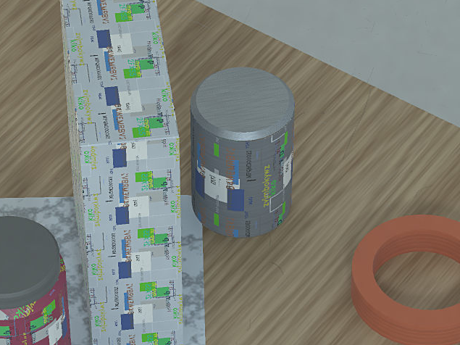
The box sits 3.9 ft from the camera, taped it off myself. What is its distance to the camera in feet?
3.9 ft
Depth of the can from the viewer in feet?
4.3 ft
